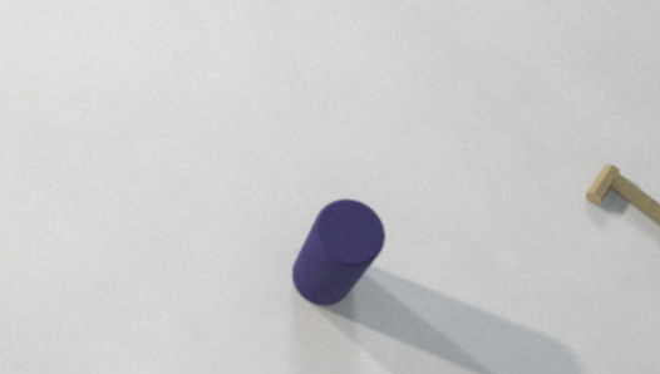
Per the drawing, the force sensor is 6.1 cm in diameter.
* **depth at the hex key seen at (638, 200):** 35 cm
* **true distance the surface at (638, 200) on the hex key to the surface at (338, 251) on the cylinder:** 17 cm
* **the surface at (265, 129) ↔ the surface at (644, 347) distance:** 19 cm
